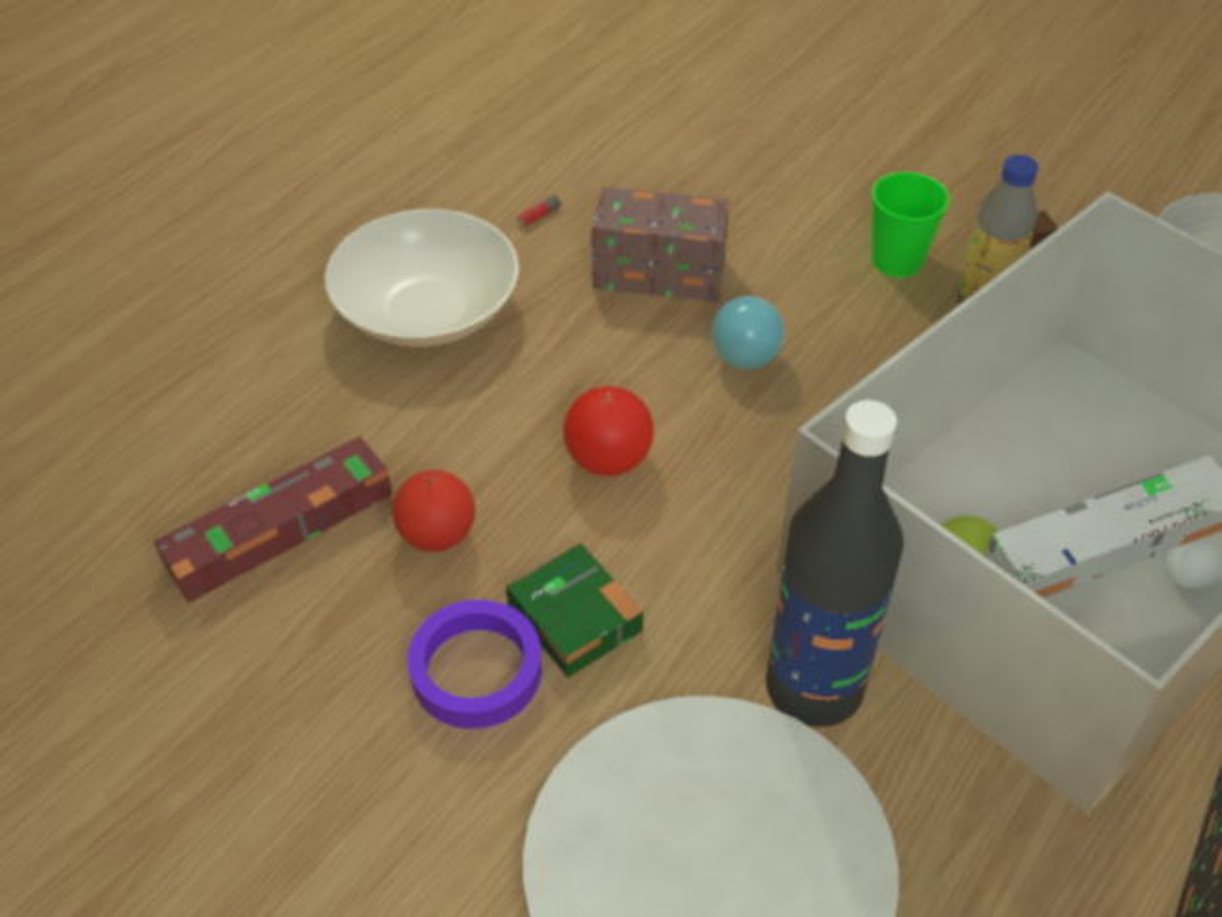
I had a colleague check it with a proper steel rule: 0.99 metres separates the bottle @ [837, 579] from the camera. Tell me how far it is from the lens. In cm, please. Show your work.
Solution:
Depth ~ 99.0 cm (your figure)
No estimate is needed, so the answer is 99.0 cm.
